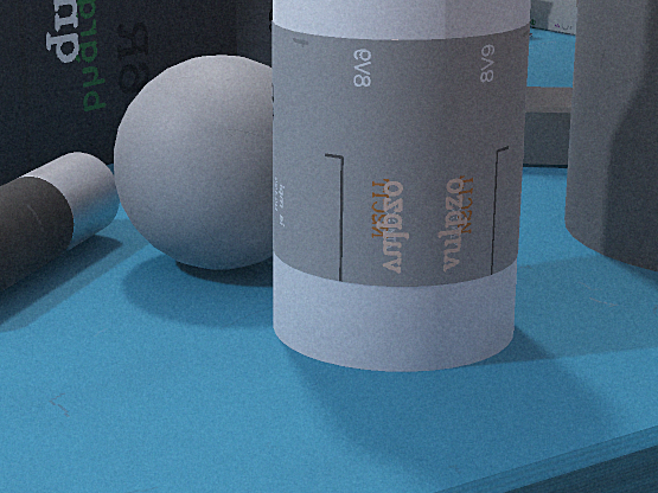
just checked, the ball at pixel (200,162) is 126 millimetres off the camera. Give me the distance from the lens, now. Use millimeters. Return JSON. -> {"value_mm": 126}
